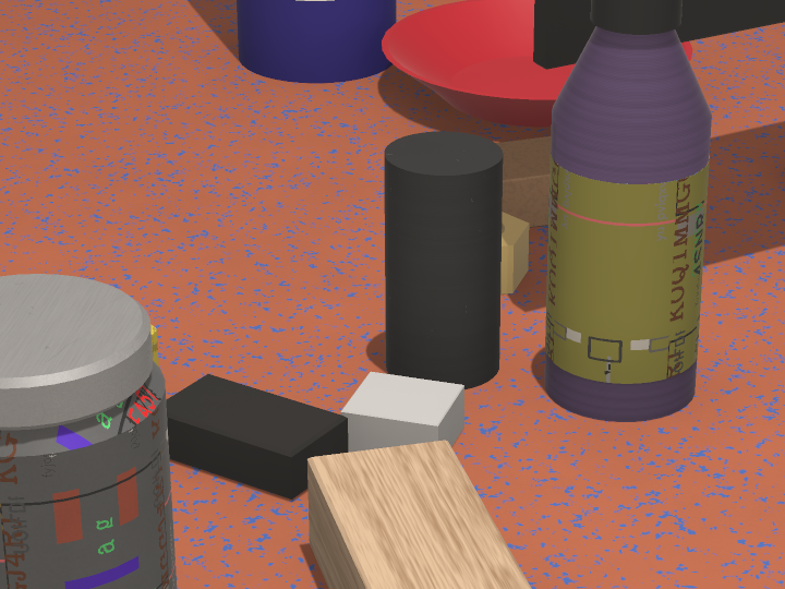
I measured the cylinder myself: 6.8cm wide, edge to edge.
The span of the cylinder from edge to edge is 6.8cm.
